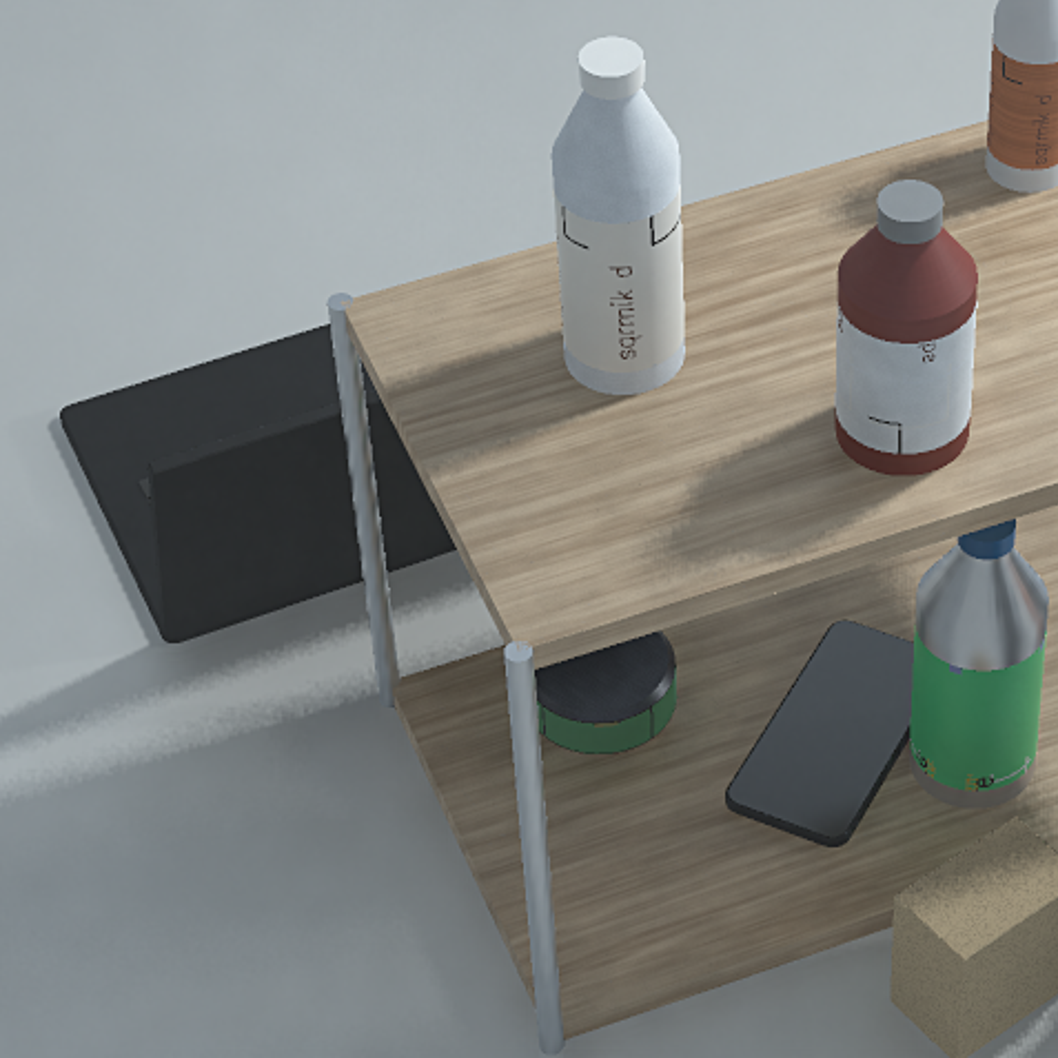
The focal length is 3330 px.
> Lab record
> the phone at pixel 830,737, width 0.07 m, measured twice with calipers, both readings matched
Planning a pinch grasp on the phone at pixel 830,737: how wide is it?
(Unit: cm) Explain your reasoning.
Real span: about 7.0 cm (your figure)
So the width is 7.0 cm.
